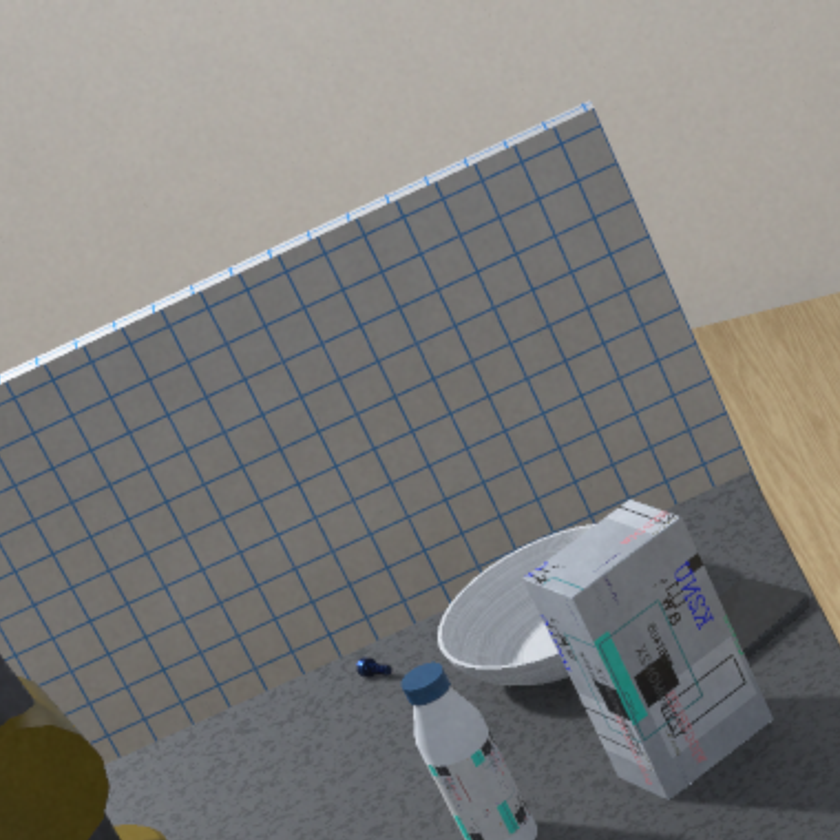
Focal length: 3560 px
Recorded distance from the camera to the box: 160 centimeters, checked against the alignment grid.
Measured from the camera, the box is 160 centimeters away.
